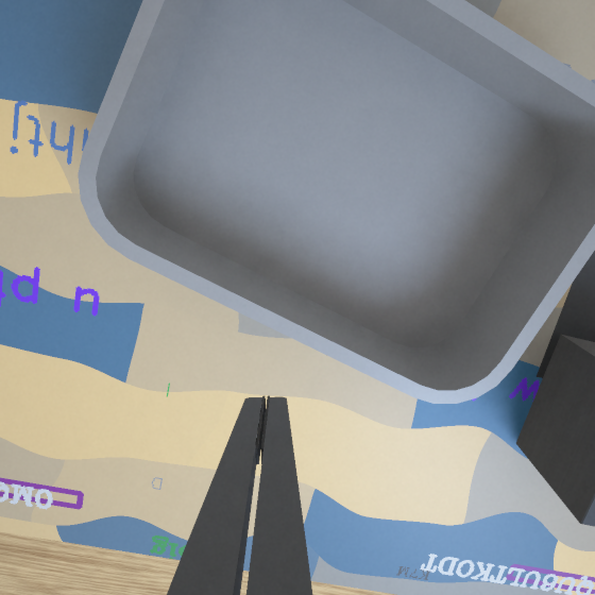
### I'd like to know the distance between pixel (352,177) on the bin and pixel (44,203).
15.8 cm.

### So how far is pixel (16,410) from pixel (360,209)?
22.5 cm.

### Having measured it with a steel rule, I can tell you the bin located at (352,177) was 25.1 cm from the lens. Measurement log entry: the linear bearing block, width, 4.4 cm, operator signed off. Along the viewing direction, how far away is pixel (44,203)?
25.3 cm.

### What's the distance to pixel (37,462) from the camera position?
29.4 cm.

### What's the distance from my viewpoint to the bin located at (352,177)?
25.1 cm.

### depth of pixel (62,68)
23.6 cm.

